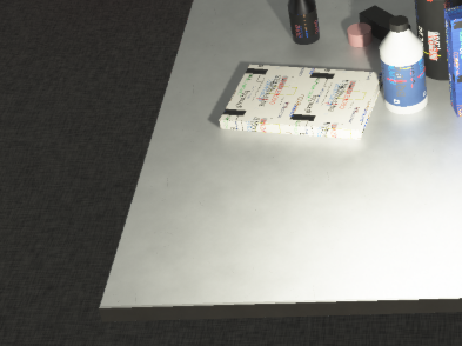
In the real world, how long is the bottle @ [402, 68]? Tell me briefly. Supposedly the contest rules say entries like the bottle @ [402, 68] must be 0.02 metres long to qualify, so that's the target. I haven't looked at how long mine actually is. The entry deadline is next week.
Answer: Along its longest axis, the bottle @ [402, 68] measures 0.16 metres.
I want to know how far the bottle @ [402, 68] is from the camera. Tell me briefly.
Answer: The z-distance from the camera to the bottle @ [402, 68] is 2.09 metres.
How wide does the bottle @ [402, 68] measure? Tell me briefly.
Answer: The bottle @ [402, 68] measures 0.07 metres across.
